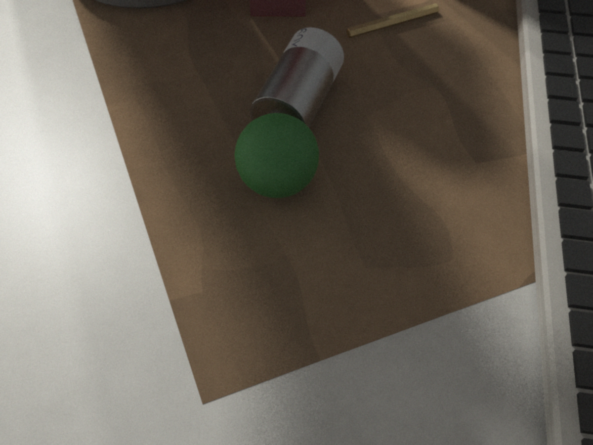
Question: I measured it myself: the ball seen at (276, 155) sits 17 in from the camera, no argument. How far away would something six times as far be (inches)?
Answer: 102 in

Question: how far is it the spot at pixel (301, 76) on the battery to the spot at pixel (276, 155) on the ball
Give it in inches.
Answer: 3.3 in

